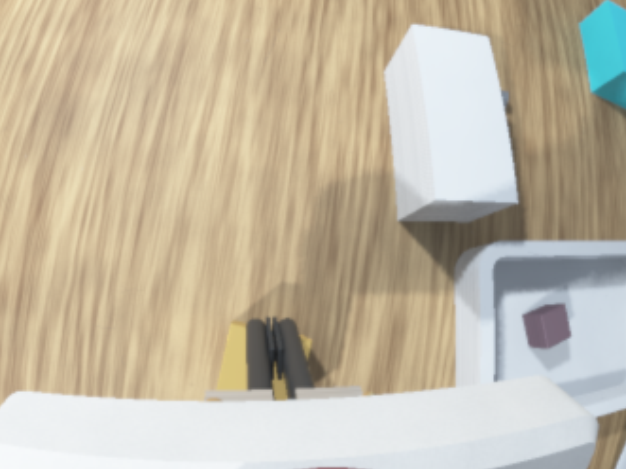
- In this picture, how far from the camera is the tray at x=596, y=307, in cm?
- roughly 23.4cm
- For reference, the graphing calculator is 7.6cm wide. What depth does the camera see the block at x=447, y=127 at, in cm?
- roughly 18.4cm
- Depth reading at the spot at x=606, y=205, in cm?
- roughly 25cm
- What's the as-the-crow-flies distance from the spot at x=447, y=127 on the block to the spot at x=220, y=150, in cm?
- roughly 11.1cm
